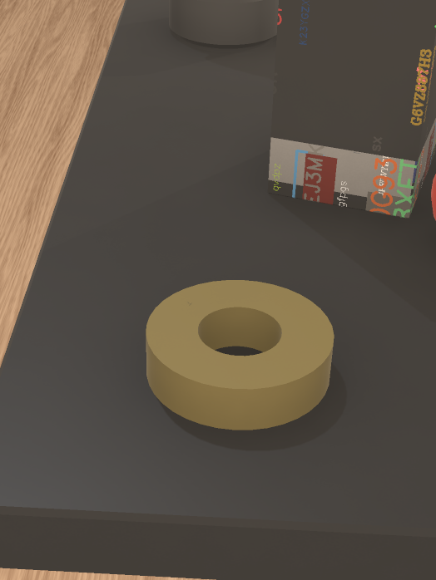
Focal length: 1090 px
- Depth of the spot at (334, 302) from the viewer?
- 46.7 cm
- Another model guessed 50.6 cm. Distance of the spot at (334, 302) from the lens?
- 46.7 cm
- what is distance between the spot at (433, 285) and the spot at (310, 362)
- 10.5 cm
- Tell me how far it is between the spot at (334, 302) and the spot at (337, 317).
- 1.2 cm
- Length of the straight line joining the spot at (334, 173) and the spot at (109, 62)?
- 21.8 cm
